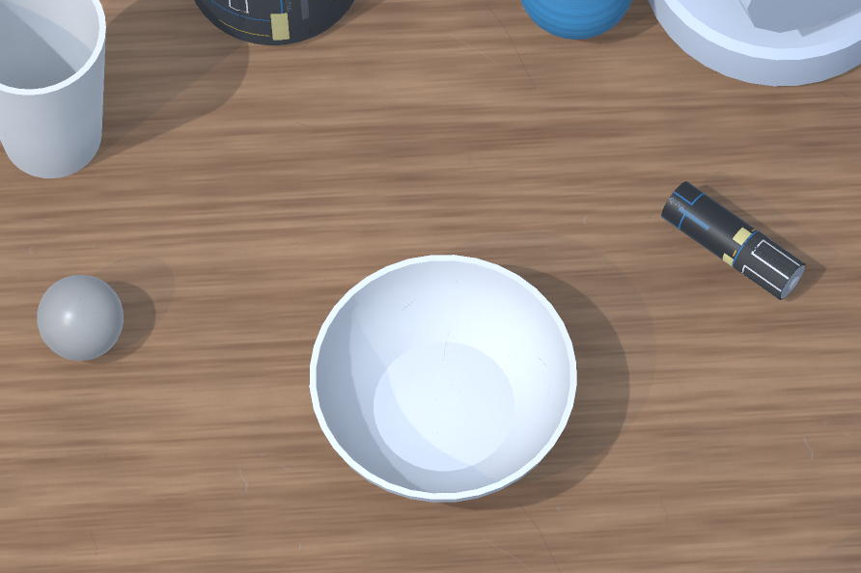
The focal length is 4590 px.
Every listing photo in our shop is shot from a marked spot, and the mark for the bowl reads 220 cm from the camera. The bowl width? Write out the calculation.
Distance = 220.0 cm (your figure)
Edge pixels: (310, 378), (575, 378)
Size in the image = 575 - 310 = 265 px
Real size = distance * size in the image / focal length = 220.0 * 265 / 4590 = 12.7 cm
